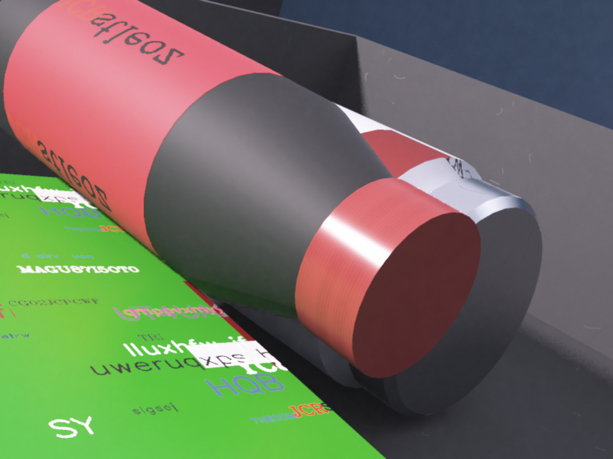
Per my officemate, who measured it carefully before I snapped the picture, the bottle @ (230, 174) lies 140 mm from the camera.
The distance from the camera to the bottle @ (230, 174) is 140 mm.
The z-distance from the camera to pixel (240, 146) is 141 mm.
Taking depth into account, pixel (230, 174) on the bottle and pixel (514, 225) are 82 mm apart.
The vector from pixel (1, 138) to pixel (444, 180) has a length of 151 mm.
